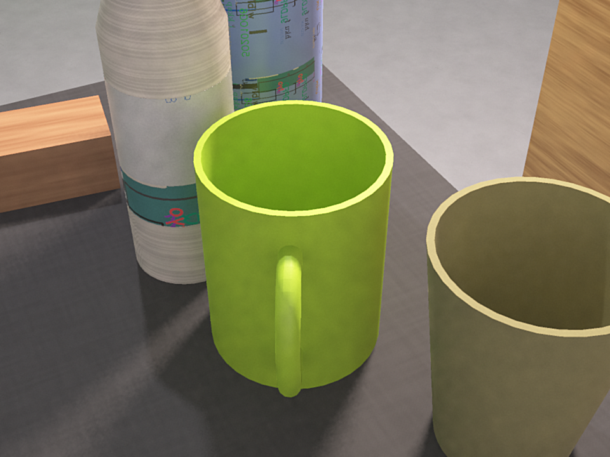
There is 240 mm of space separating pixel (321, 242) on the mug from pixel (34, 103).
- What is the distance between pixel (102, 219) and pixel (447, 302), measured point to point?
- It comes to 186 mm.
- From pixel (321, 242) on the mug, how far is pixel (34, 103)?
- Using the given value, 240 mm.
